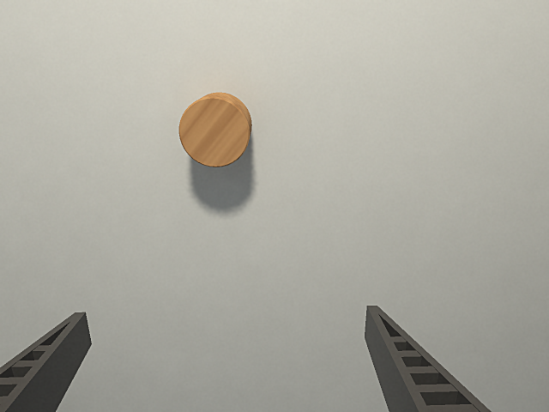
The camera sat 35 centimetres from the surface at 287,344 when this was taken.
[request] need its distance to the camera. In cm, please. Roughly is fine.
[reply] 35
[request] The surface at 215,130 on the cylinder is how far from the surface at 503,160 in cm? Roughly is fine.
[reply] 21
